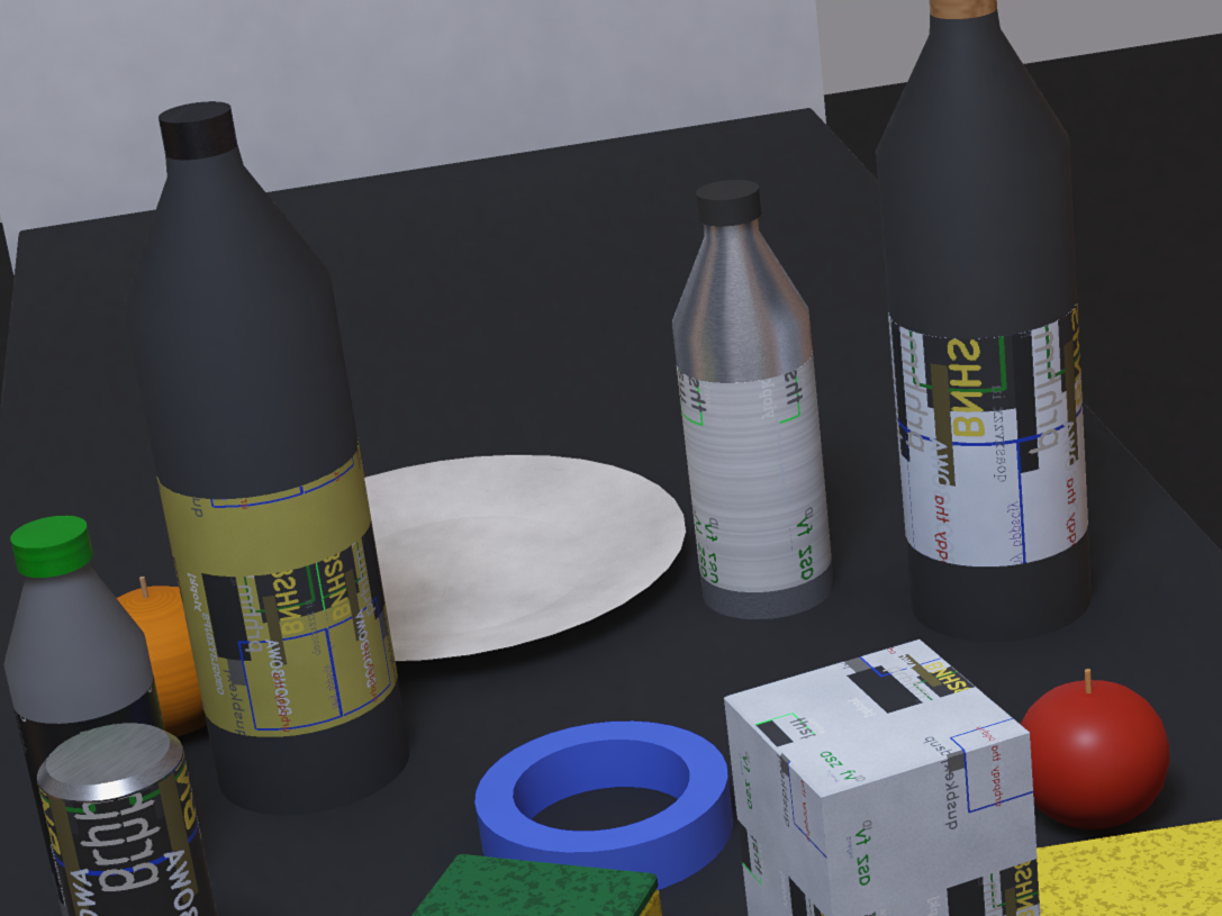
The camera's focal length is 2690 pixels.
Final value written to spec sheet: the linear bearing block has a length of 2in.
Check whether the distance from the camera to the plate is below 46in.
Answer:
no
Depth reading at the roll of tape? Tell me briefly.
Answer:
The range from the camera to the roll of tape is 46.8in.
